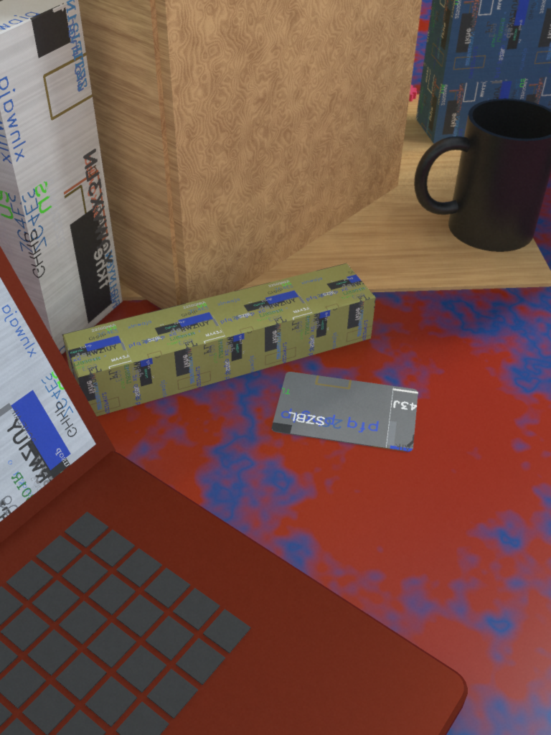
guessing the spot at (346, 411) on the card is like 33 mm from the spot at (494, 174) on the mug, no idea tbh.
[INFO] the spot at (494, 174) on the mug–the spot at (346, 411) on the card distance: 221 mm.
